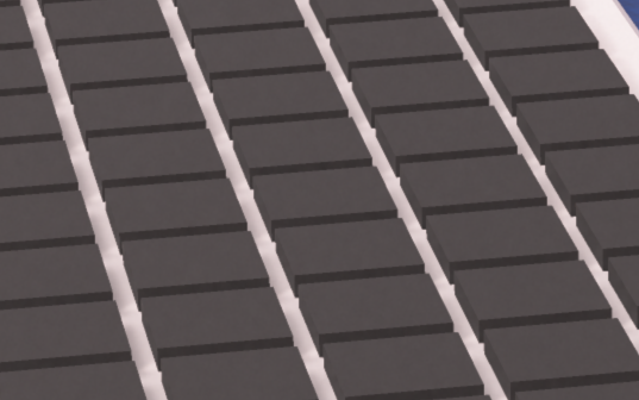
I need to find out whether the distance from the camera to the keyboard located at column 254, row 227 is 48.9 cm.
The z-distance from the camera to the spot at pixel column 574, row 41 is 64.1 cm.
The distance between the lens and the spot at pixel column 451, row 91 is 62.3 cm.
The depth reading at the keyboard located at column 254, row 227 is 58.6 cm.
